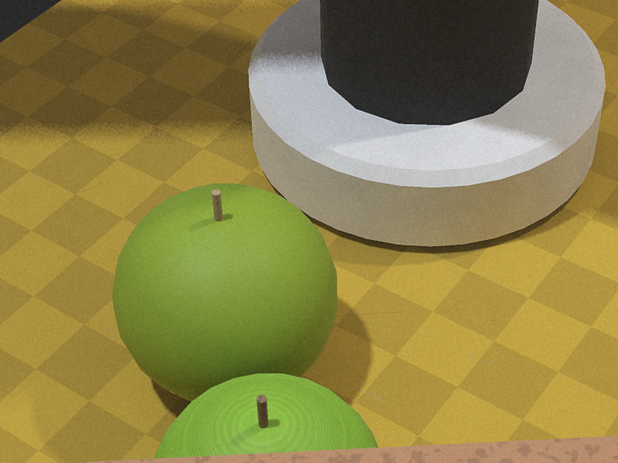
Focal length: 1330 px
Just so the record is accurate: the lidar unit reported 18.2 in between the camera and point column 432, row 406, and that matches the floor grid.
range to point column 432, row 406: 18.2 in
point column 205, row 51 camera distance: 24.2 in
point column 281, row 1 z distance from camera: 25.3 in
